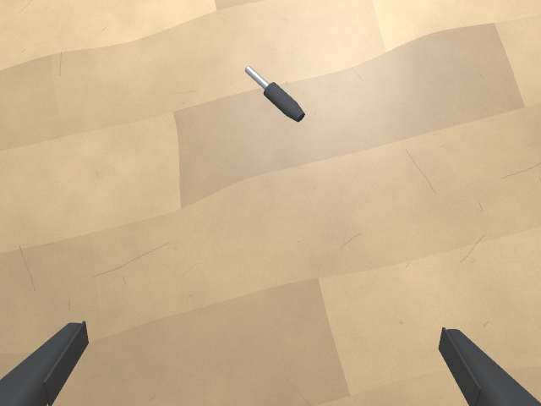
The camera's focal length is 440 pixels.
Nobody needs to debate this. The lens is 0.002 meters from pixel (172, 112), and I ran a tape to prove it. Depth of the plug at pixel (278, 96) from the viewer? 0.223 meters
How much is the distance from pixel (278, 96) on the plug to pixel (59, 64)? 0.135 meters
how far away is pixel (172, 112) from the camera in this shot Roughly 0.239 meters. The 0.002 meters figure must have the wrong number or unit.
